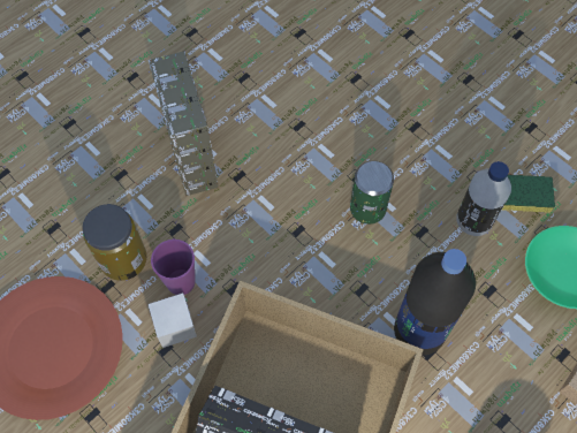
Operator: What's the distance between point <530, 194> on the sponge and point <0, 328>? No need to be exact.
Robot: around 3ft
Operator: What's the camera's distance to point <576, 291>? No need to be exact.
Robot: around 4ft
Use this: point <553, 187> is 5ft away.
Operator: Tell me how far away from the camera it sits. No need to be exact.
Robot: 5ft
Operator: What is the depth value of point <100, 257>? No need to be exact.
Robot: around 4ft
